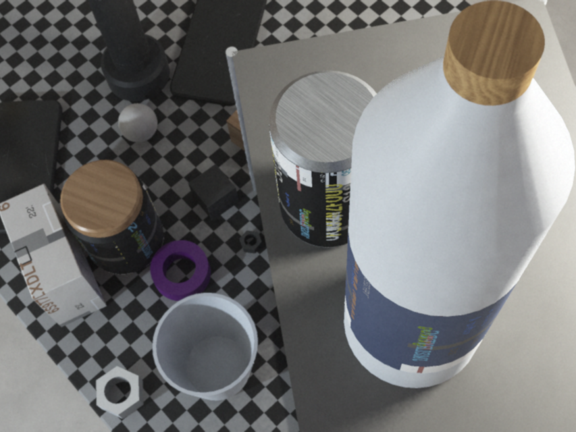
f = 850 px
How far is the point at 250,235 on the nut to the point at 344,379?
12.4 inches
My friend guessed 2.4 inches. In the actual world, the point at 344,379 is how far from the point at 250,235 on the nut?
12.4 inches
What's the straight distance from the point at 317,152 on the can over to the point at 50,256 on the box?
14.4 inches
